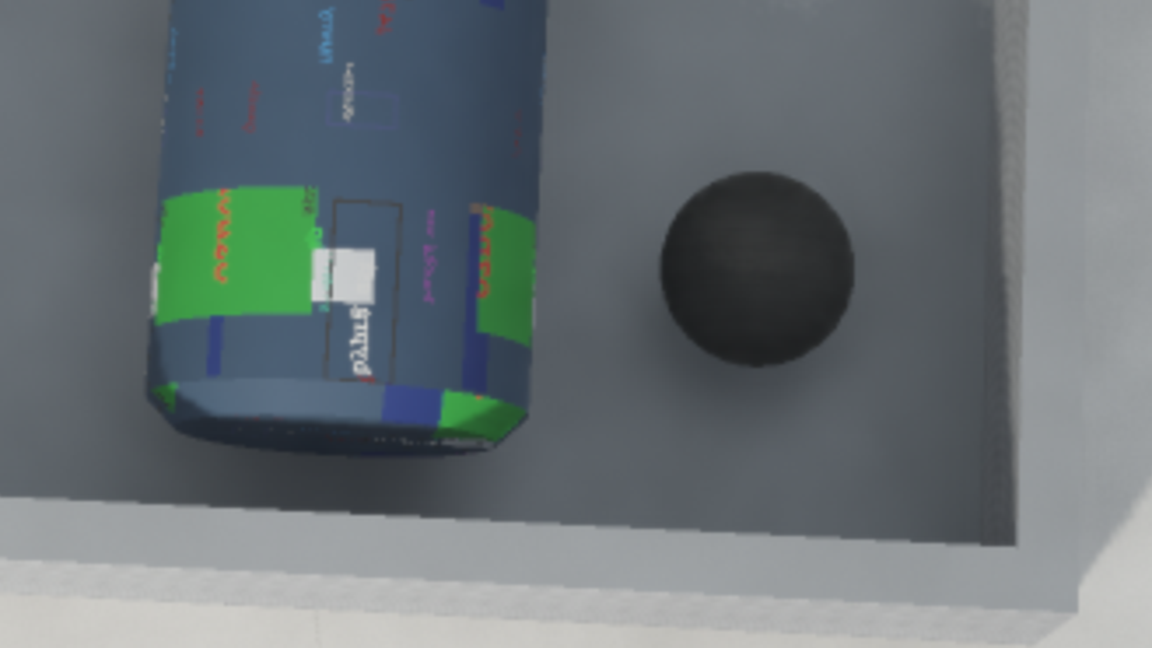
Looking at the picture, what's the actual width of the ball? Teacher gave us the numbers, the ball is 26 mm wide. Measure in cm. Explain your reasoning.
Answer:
Real size ≈ 2.6 cm (as stated)
No estimate is needed, so the answer is 2.6 cm.
